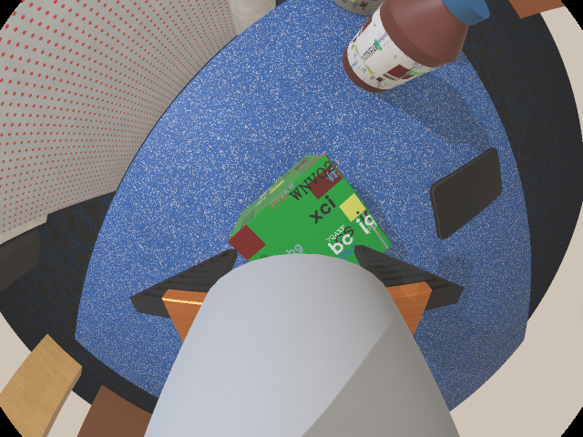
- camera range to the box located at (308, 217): 133 mm.
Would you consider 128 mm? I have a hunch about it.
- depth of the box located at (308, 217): 133 mm.
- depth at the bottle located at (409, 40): 83 mm.
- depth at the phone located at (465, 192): 211 mm.
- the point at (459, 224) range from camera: 222 mm.
